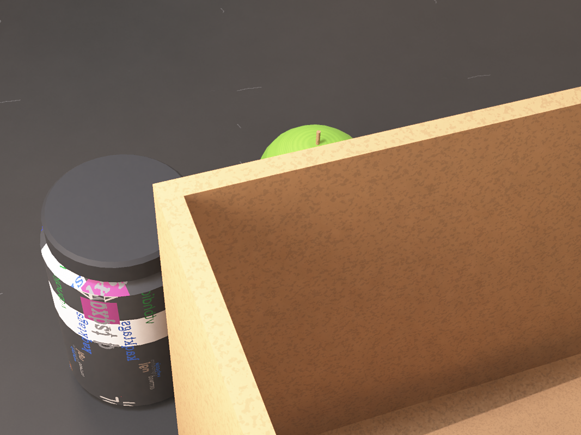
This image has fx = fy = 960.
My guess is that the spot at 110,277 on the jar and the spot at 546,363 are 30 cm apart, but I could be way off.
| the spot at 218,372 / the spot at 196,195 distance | 7.6 cm. |
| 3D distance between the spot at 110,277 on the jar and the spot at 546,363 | 26.9 cm. |
